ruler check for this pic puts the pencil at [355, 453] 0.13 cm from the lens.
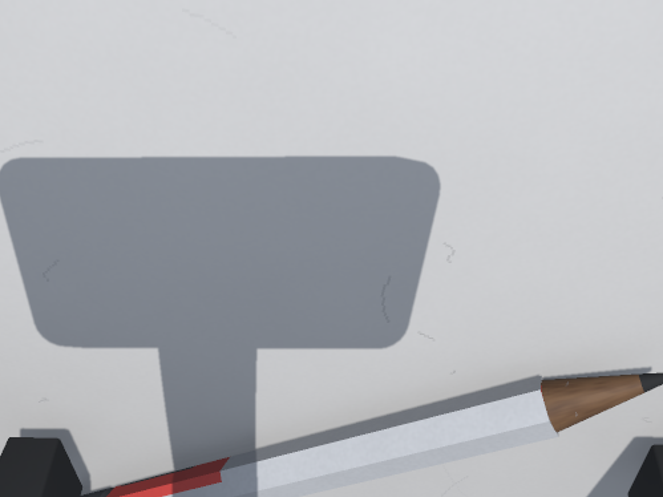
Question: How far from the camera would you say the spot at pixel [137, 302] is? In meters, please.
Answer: 0.116 m

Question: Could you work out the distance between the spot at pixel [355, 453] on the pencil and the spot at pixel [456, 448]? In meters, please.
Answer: 0.017 m

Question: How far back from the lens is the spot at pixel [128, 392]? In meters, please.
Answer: 0.132 m

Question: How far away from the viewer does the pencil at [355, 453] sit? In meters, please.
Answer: Roughly 0.13 m. The 0.13 cm figure must have the wrong number or unit.

